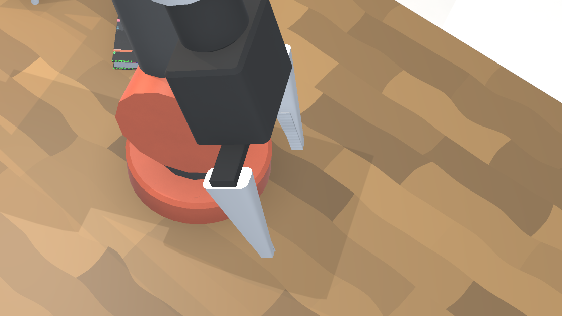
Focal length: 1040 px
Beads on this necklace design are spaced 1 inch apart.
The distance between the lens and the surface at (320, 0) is 44.9 inches.
